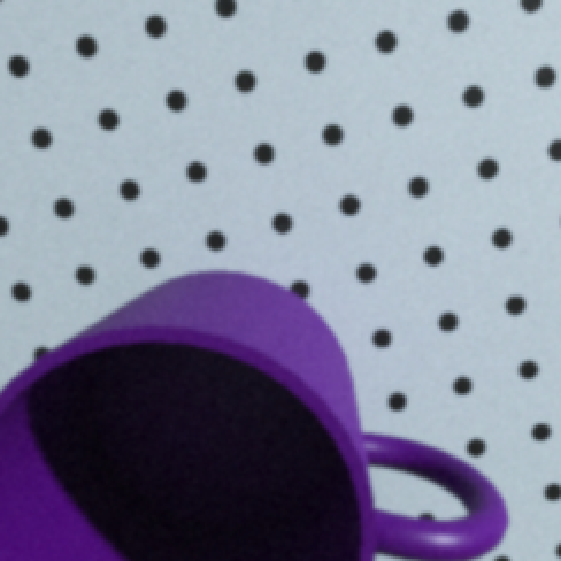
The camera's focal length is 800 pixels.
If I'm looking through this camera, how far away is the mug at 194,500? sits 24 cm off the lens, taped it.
24 cm
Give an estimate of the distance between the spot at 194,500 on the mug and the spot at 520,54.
15.9 cm
